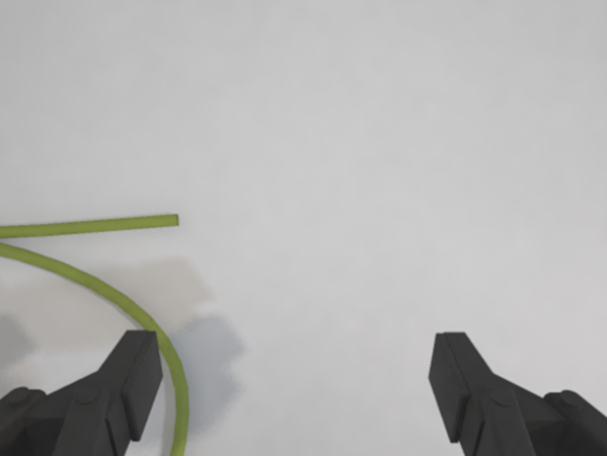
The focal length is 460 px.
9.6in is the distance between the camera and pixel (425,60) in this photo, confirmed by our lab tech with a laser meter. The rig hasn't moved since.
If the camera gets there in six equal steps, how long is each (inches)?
1.6in
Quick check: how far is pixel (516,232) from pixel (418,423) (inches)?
4.1in
